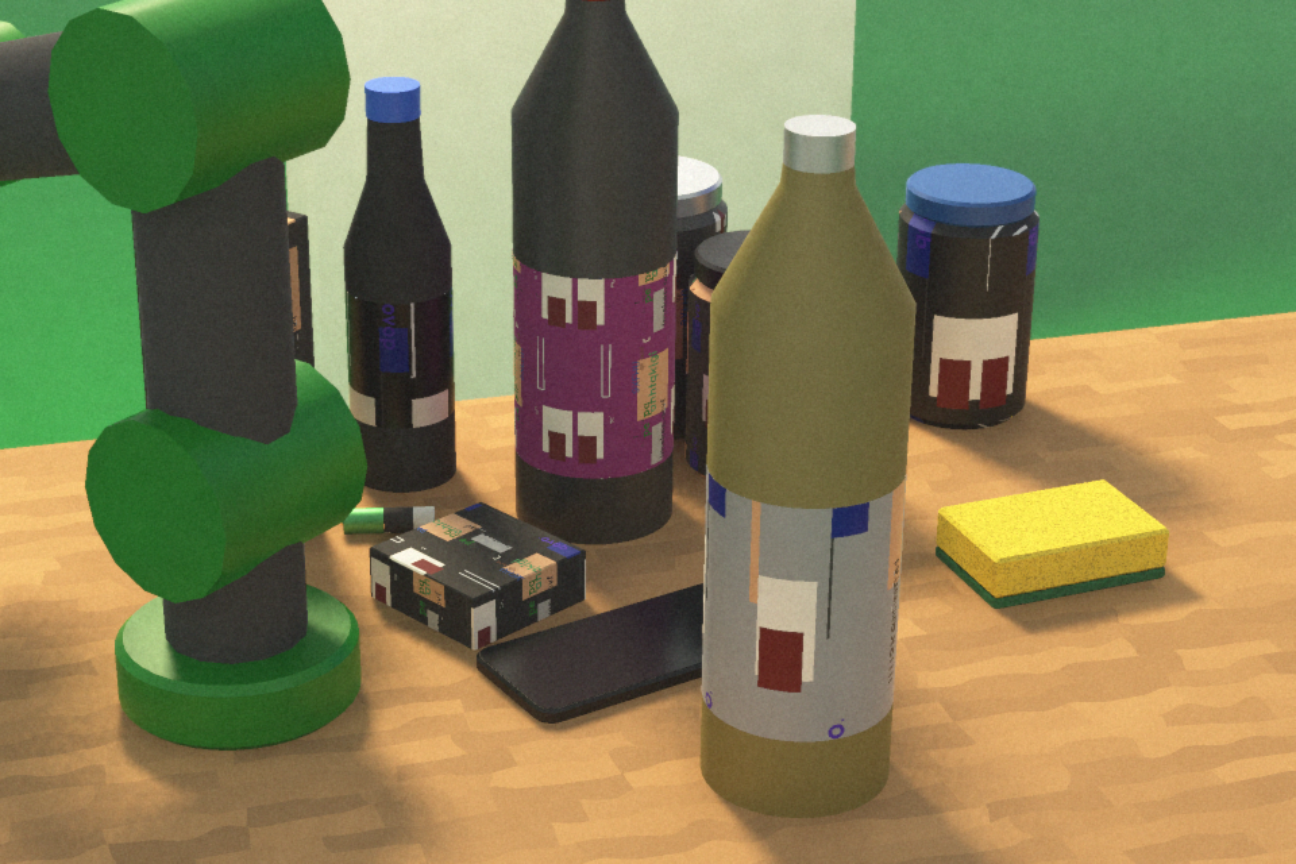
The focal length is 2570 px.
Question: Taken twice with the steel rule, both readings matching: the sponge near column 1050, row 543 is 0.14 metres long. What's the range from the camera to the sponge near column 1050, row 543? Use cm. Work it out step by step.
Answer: True span = 14.0 cm (your figure)
Endpoints: (942, 562), (1161, 525)
Apparent span = √((1161 − 942)² + (562 − 525)²) = 222 px
Distance from the camera = focal length × true span / apparent span = 2570 × 14.0 / 222 = 162.1 cm
